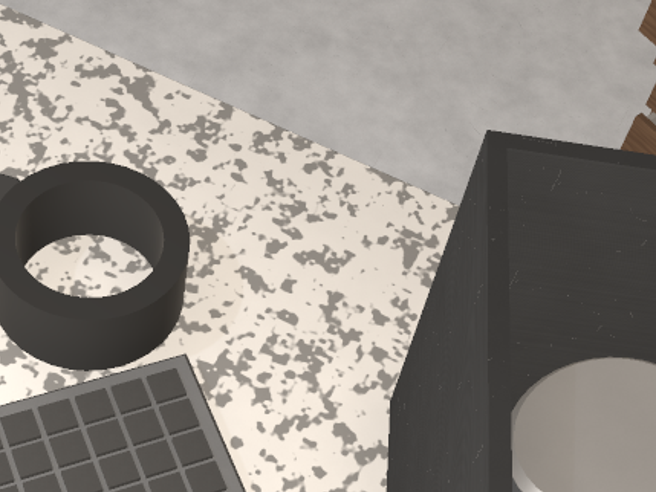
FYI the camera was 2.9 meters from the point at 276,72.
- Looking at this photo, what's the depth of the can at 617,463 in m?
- Depth: 0.75 meters.
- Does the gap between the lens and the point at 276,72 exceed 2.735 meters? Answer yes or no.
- yes
